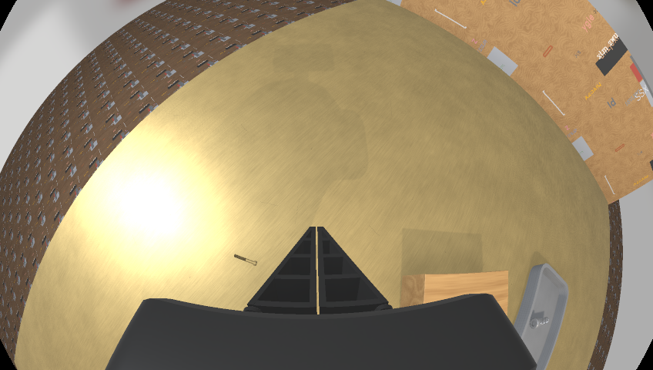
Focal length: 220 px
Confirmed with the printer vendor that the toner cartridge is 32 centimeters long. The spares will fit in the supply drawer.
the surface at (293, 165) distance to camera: 23 centimeters.
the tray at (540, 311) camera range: 17.6 centimeters.
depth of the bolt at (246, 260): 18.4 centimeters.
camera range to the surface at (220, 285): 17.5 centimeters.
